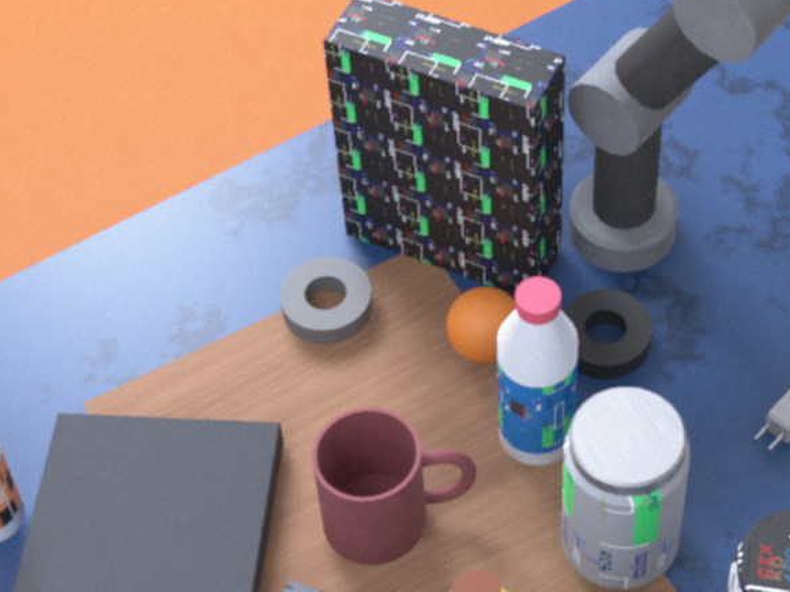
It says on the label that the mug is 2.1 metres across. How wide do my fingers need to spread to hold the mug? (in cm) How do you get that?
2.1 metres can't be right, so I'll go by the picture.
Distance from the camera ≈ 128.0 cm
Edges: (322, 428), (424, 525)
Span in pixels = √((424 − 322)² + (525 − 428)²) = 141 px
Focal length ≈ 1870 px
True span = distance from the camera × span in pixels / focal length = 128.0 × 141 / 1870 = 9.7 cm
